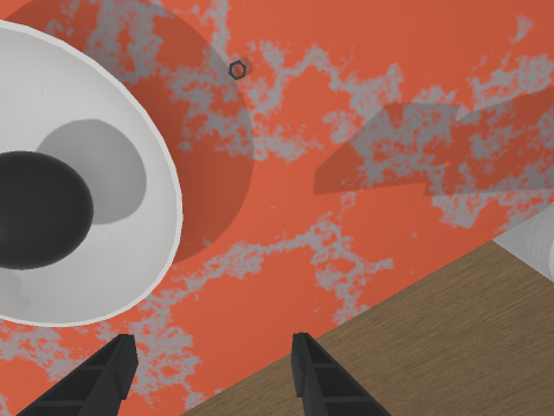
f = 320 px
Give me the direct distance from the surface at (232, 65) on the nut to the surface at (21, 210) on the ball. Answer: 5.3 inches
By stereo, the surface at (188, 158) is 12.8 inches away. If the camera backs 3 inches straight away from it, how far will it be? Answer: 15.8 inches
